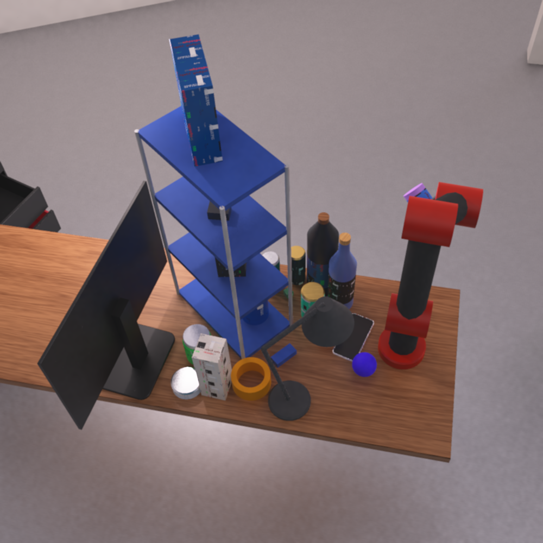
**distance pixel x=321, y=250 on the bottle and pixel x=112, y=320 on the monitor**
0.58 m

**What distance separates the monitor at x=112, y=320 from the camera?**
1.75 m

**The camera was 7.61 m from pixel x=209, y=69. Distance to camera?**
7.61 m

